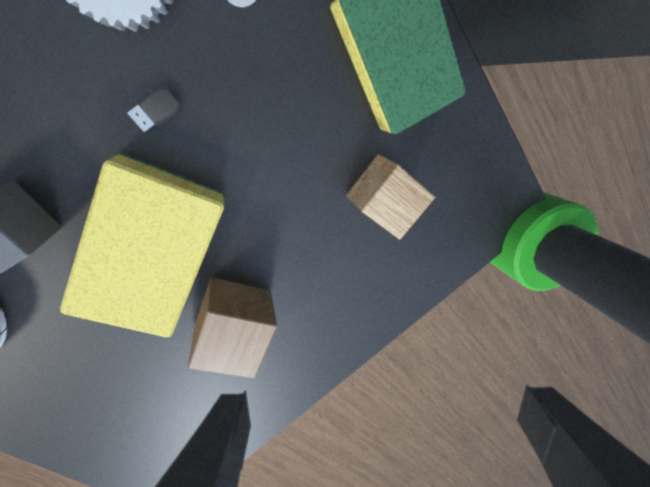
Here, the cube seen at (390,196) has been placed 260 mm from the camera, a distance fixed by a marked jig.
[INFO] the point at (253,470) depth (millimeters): 1455
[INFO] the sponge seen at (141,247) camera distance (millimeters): 244
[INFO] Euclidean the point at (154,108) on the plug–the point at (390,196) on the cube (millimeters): 166
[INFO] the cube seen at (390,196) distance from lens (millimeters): 260
